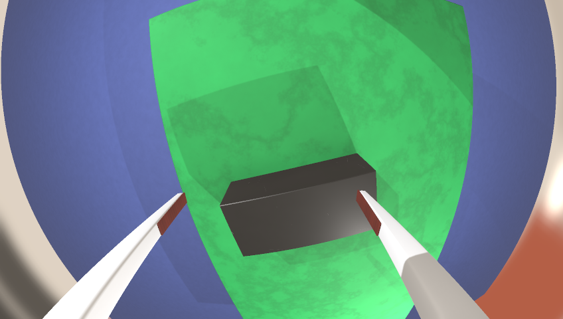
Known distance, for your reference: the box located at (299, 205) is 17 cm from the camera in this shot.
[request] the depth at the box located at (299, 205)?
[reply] The depth is 17 cm.
